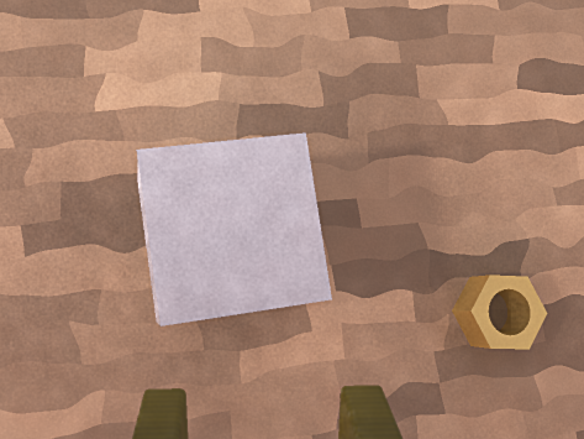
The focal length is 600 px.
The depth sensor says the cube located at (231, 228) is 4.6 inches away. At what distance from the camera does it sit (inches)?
4.6 inches
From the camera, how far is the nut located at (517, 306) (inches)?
6.4 inches
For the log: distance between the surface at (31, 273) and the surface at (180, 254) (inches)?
1.9 inches
